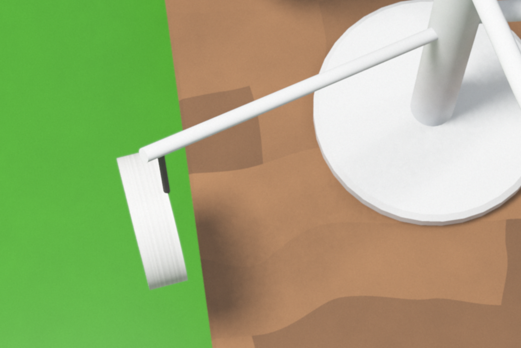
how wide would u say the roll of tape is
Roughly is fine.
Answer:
2 cm
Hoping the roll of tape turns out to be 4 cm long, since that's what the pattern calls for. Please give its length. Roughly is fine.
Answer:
6 cm
